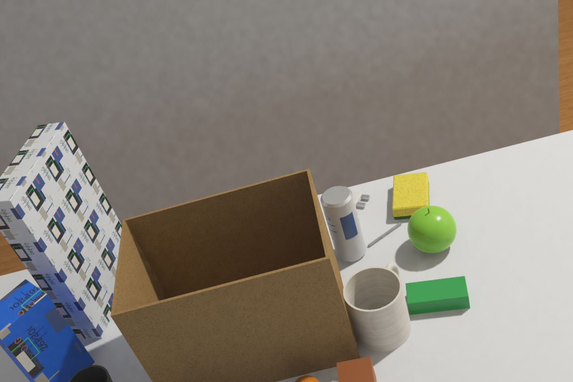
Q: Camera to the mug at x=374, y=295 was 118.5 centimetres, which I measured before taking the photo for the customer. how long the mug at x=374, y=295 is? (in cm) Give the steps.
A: Depth: about 118.5 cm (given)
Edge pixels: (367, 267), (386, 351)
Span in the image = sqrt((386 - 367)^2 + (351 - 267)^2) = 86 px
Focal length: about 690 px
Actual span = depth * span in the image / focal length = 118.5 * 86 / 690 = 14.8 cm
